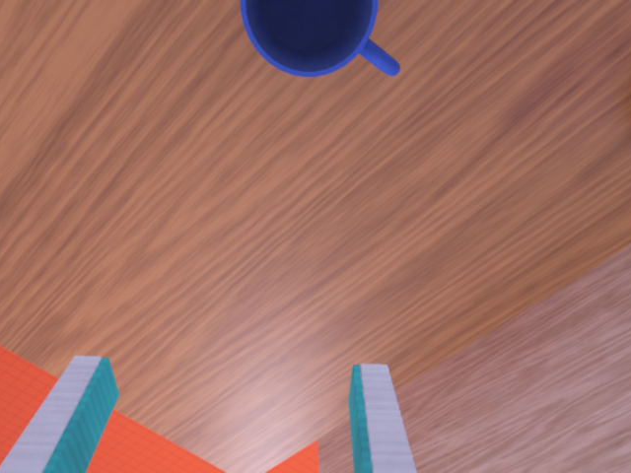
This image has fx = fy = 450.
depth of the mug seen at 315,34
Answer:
34.4cm
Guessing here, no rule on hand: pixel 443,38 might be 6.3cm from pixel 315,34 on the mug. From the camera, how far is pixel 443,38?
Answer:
35.3cm
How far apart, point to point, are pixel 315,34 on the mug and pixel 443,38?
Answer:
10cm
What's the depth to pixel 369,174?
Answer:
40.8cm
